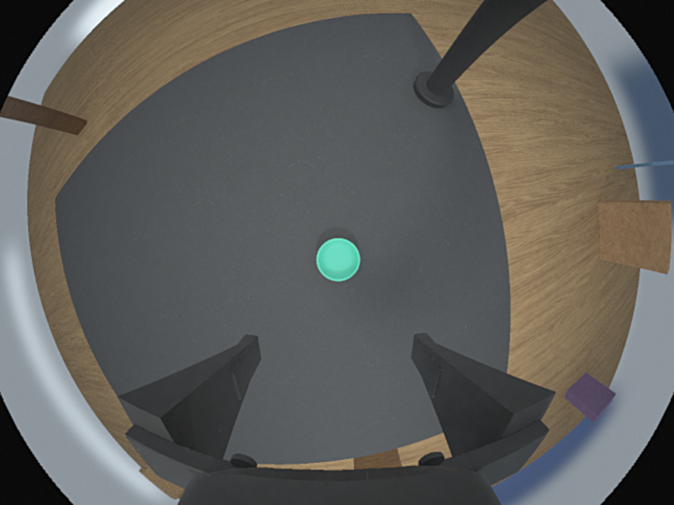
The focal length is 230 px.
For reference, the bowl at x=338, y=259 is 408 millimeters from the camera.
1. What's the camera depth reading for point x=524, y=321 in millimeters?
That's 1143 millimeters.
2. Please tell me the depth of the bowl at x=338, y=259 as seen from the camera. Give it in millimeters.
408 millimeters from the camera.
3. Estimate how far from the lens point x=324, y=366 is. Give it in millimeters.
It's 441 millimeters away.
